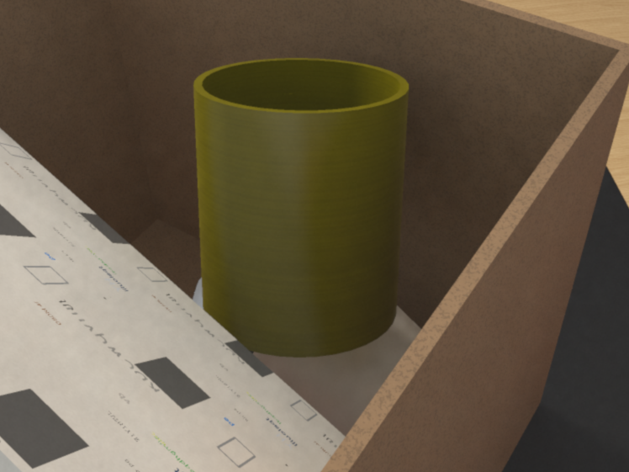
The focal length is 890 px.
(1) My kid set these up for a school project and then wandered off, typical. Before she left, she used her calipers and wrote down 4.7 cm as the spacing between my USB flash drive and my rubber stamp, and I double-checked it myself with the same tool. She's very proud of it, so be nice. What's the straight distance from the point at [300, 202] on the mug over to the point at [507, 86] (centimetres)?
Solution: 9.8
